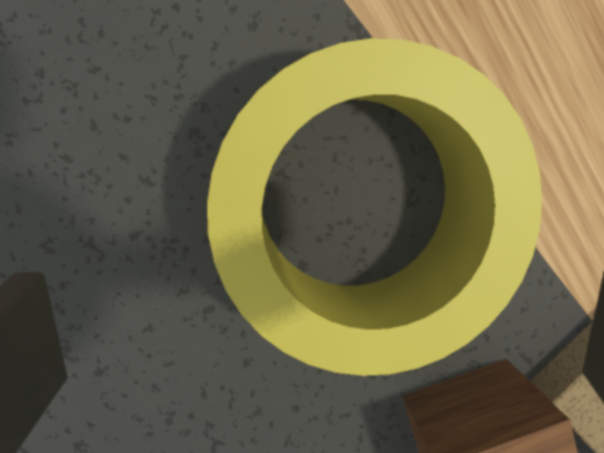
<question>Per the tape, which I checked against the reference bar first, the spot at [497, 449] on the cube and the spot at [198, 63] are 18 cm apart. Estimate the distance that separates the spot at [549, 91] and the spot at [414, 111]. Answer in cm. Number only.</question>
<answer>6.7</answer>
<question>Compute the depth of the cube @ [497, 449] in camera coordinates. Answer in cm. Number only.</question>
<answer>19</answer>
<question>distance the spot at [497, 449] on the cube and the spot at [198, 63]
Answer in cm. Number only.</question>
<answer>18</answer>
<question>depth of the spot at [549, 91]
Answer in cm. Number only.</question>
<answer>21.8</answer>
